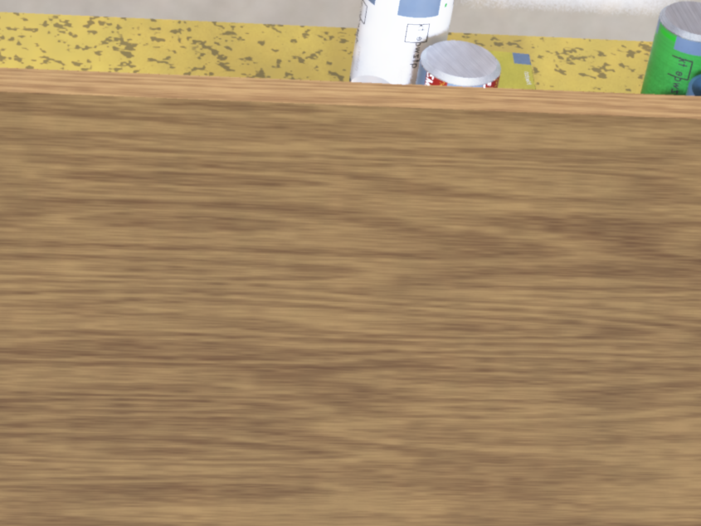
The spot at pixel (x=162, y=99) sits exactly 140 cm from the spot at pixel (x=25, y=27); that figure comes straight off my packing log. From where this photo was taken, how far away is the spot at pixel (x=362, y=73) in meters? It's 2.575 m away.
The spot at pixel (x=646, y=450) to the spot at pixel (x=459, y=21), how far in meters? 1.6 m
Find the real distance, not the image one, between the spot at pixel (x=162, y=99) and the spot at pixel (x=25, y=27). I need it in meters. According to the information above, 1.4 m.
